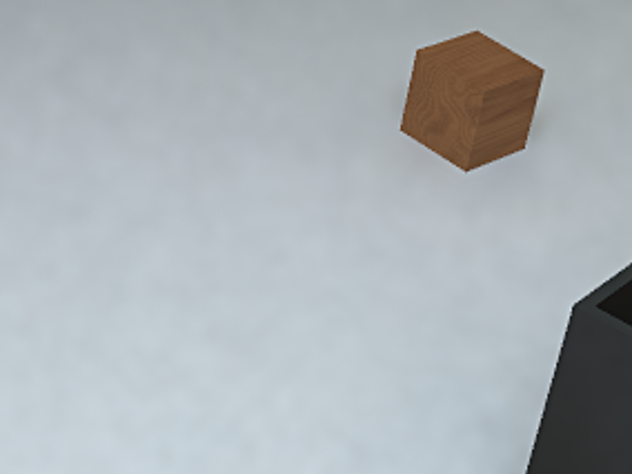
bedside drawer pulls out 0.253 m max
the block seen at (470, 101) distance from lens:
0.916 m.
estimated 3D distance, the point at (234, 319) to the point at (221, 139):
0.145 m.
